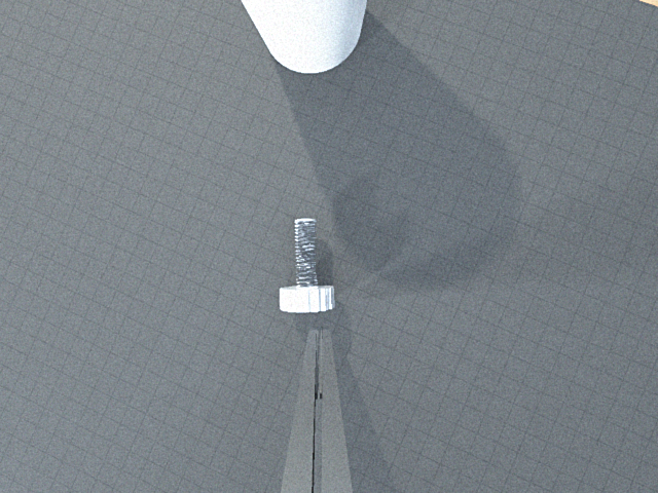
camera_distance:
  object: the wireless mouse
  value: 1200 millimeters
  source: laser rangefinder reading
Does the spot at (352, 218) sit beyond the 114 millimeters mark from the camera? Yes
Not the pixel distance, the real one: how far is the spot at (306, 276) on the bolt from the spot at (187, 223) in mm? 69 millimeters
